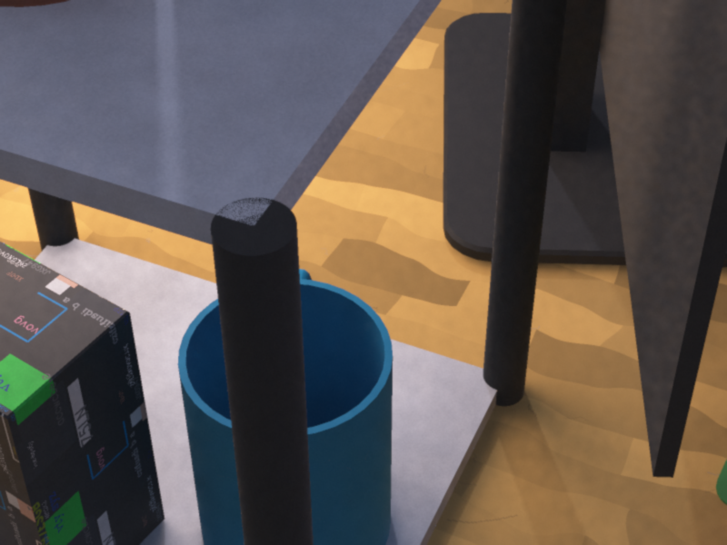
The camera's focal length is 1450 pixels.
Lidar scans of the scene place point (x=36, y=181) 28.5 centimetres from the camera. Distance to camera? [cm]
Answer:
28.5 centimetres
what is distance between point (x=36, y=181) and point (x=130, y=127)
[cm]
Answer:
2.1 centimetres
